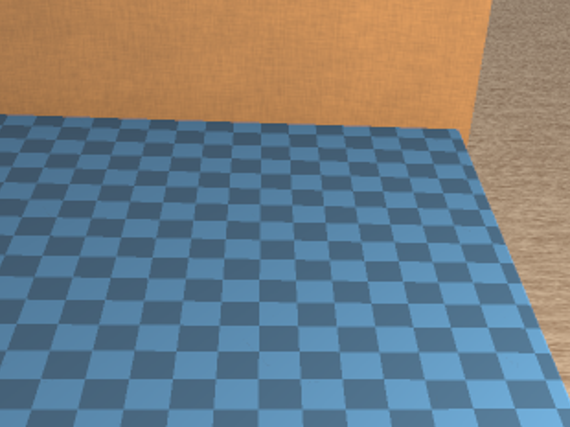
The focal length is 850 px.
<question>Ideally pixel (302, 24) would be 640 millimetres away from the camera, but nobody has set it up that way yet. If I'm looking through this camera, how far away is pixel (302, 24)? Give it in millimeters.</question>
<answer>Approx. 748 millimetres</answer>
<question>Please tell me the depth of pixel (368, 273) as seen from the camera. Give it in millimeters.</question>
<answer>Approx. 597 millimetres</answer>
